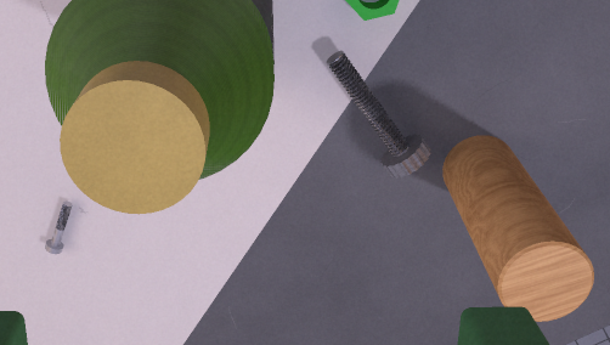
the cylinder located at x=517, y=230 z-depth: 251 mm
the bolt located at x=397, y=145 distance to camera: 305 mm
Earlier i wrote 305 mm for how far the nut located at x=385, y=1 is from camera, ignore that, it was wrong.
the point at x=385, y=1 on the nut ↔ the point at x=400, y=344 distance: 161 mm
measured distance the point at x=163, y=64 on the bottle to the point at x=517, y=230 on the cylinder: 135 mm
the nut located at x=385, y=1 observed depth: 286 mm
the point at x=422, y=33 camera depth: 300 mm
